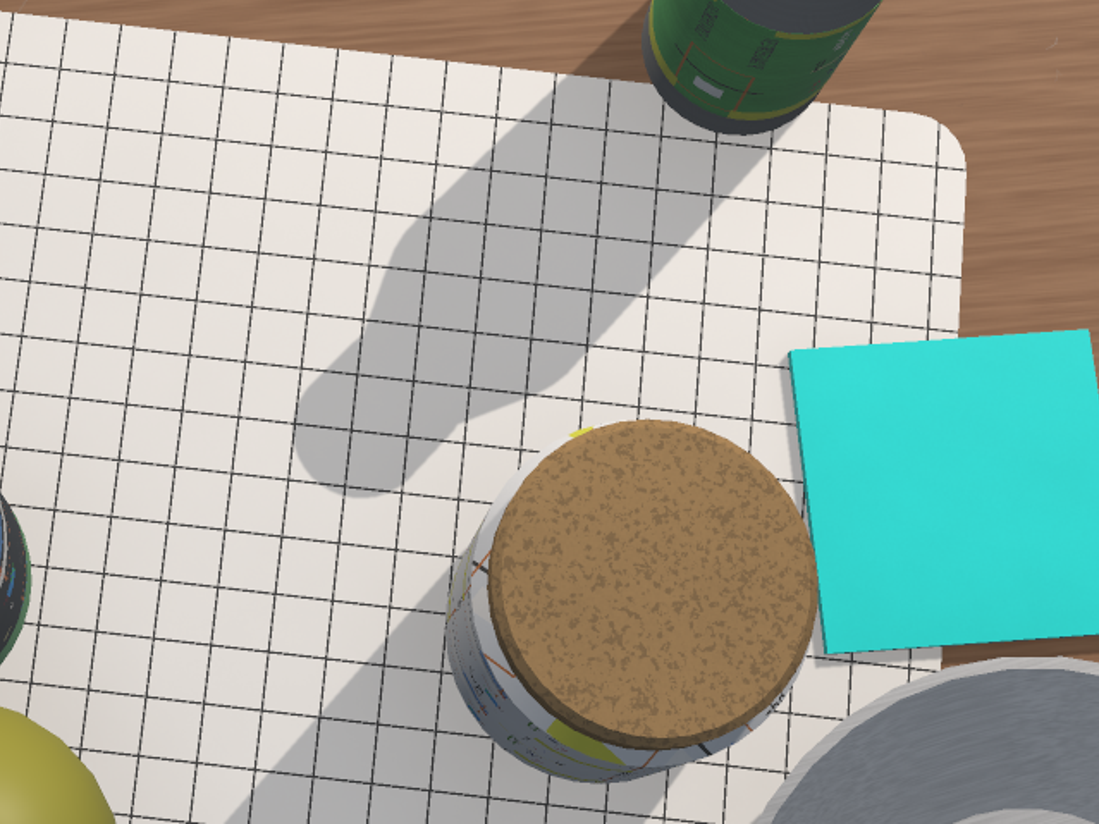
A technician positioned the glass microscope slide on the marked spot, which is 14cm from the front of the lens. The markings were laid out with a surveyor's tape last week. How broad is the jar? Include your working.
Distance from the camera: about 57.9 cm
Edges: (576, 432), (681, 764)
Size in the image = sqrt((681 - 576)^2 + (764 - 432)^2) = 348 px
Focal length: about 2720 px
True size = distance from the camera * size in the image / focal length = 57.9 * 348 / 2720 = 7.4 cm
